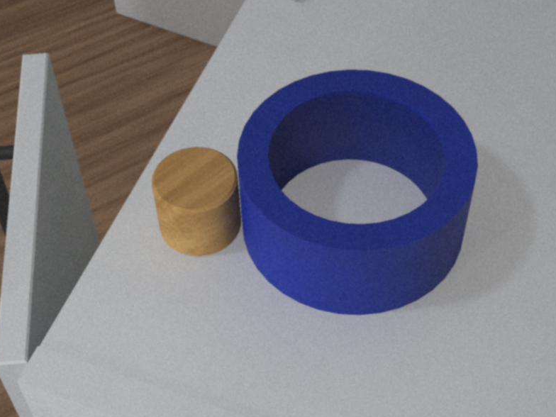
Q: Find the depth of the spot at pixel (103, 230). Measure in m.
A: 0.712 m.
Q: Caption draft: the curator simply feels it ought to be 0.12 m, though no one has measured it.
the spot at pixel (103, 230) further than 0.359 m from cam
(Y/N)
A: Y.
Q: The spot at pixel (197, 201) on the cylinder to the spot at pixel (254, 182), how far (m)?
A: 0.029 m.
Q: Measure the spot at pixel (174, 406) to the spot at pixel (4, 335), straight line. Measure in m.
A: 0.084 m.
